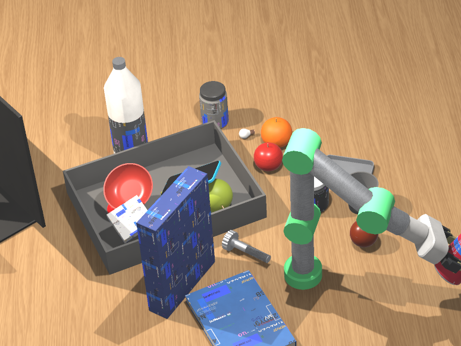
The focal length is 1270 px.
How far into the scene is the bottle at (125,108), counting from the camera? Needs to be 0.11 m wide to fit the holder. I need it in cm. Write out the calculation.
Real size: about 8.7 cm
Edge pixels: (106, 106), (142, 101)
Apparent size = sqrt((142 - 106)^2 + (106 - 101)^2) = 36 px
Distance from the camera = focal length * real size / apparent size = 1270 * 8.7 / 36 = 306.9 cm
